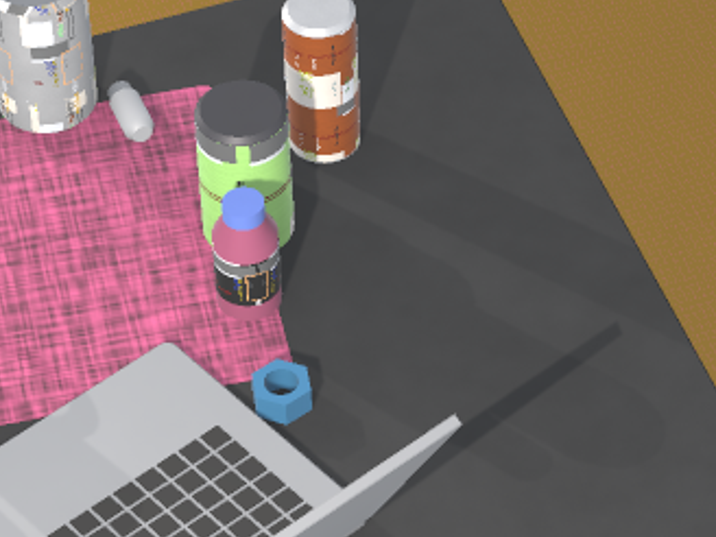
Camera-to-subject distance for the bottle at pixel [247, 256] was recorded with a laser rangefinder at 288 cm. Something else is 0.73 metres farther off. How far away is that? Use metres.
3.61 metres
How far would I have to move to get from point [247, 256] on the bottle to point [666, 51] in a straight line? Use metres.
1.26 metres
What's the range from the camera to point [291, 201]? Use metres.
2.96 metres
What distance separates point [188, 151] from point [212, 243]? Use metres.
0.17 metres
